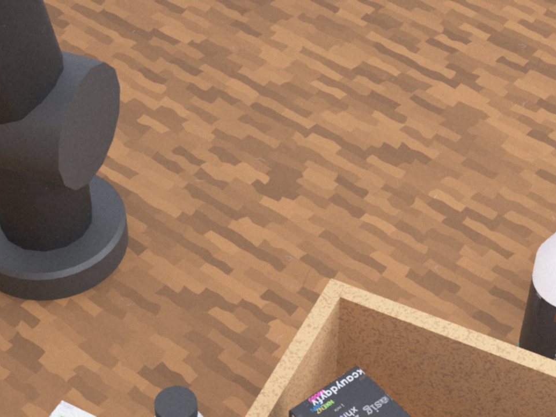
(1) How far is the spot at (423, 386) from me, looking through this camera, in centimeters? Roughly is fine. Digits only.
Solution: 105
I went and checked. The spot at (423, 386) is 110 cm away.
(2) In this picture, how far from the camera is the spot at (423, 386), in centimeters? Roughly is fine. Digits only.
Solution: 110
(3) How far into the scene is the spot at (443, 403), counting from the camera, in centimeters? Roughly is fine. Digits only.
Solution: 110
